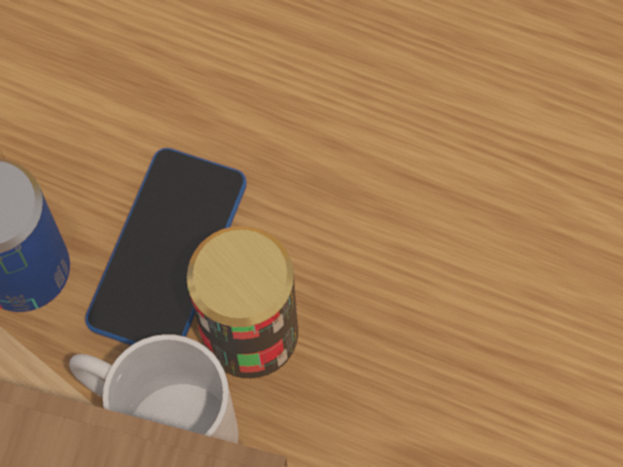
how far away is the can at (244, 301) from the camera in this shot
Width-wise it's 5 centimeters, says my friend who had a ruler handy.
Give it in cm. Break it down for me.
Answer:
Actual size = 5.0 cm (your figure)
Edges: (193, 307), (295, 298)
Size in pixels = √((295 − 193)² + (307 − 298)²) = 102 px
Focal length ≈ 1640 px
Distance = focal length × actual size ÷ size in pixels = 1640 × 5.0 ÷ 102 = 80.4 cm
